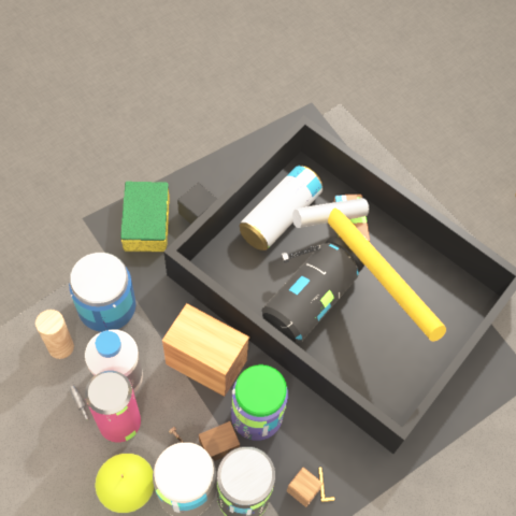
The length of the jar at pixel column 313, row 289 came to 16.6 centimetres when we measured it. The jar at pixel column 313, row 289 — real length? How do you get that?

Actual size = 16.6 cm (as stated)
Answer: 16.6 cm
